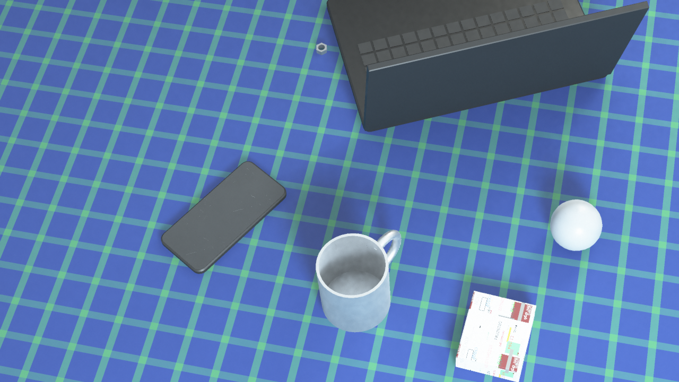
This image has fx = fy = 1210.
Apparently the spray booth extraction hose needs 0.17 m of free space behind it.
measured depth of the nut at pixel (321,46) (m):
1.52
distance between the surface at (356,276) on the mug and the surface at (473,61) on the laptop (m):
0.27
